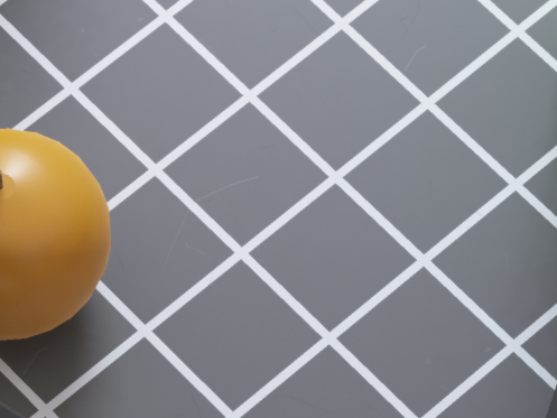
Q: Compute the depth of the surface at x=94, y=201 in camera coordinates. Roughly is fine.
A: 1.3 meters
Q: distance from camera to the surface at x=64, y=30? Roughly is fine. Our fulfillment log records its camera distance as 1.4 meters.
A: 1.4 meters
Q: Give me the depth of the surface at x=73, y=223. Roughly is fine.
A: 1.3 meters
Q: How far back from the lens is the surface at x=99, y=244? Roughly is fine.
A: 1.3 meters
